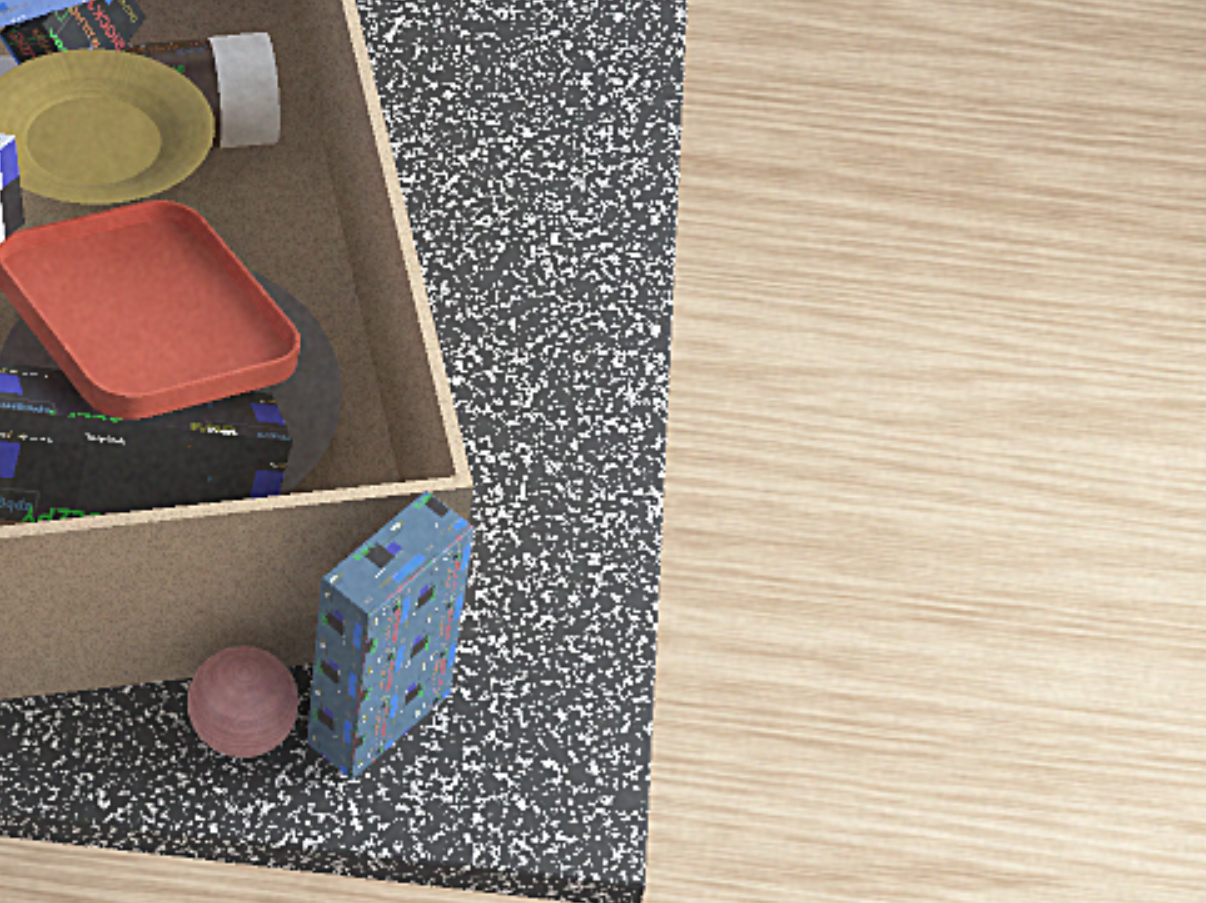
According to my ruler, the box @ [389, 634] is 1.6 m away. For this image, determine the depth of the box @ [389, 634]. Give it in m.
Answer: 1.6 m
